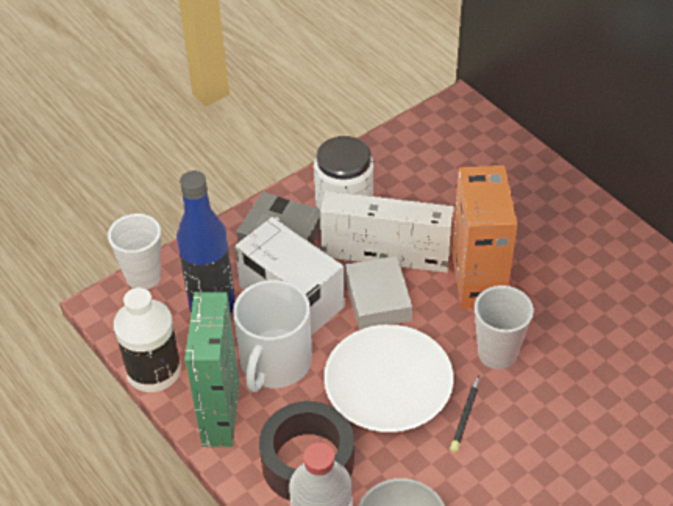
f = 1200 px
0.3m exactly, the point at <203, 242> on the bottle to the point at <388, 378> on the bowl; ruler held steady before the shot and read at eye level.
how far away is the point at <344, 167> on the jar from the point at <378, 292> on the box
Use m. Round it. 0.2m
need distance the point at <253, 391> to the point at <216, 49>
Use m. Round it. 1.6m
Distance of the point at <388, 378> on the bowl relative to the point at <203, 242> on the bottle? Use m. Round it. 0.3m
